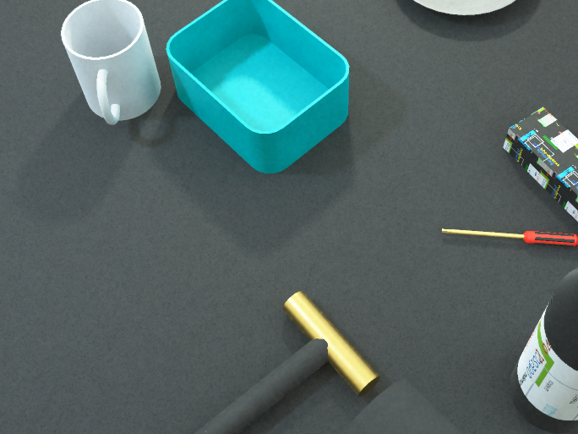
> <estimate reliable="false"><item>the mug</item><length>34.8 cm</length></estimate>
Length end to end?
about 14 cm
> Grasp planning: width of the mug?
about 8.5 cm
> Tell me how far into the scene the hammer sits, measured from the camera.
about 75.2 cm
